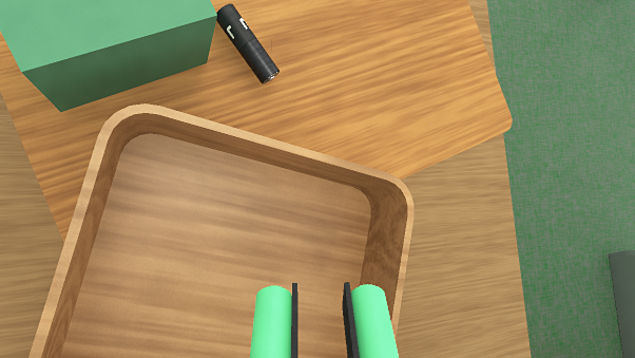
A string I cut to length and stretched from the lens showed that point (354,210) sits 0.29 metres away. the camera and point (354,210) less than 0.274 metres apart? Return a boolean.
False
